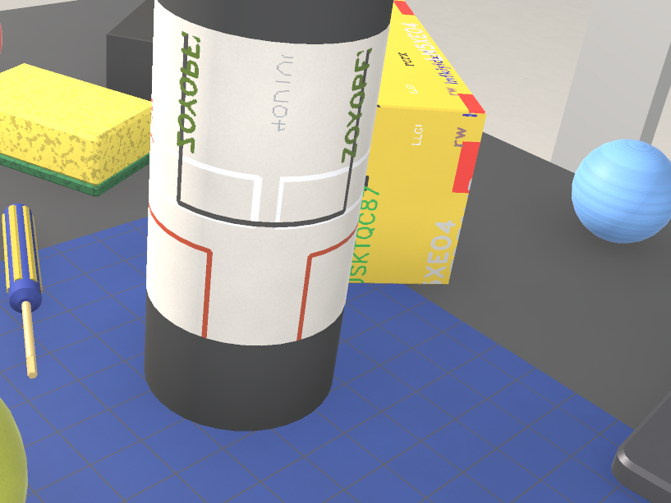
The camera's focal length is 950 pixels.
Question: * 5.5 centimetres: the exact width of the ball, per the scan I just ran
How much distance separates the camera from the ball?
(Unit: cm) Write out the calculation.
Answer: Real size = 5.5 cm (your figure)
Edges: (588, 228), (663, 153)
Size in pixels = sqrt((663 - 588)**2 + (228 - 153)**2) = 106 px
Distance = focal length * real size / size in pixels = 950 * 5.5 / 106 = 49.3 cm
